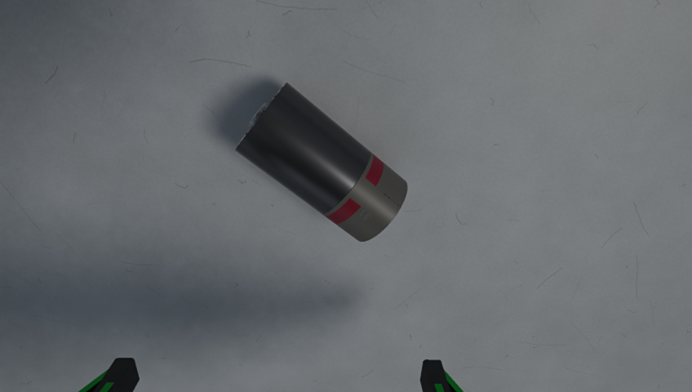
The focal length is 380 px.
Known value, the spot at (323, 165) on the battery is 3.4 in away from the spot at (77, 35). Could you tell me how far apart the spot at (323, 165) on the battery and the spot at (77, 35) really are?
3.4 in
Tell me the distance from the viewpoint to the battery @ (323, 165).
roughly 4.2 in
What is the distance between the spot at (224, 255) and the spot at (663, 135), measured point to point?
roughly 6.5 in
